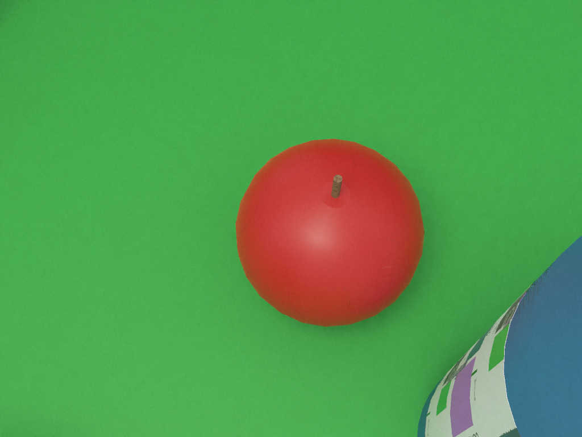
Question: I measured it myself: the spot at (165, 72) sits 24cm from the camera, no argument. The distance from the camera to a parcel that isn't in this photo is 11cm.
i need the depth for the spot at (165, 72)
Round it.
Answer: You said it's 24cm.

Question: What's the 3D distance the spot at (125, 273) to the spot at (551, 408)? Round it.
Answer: 14cm

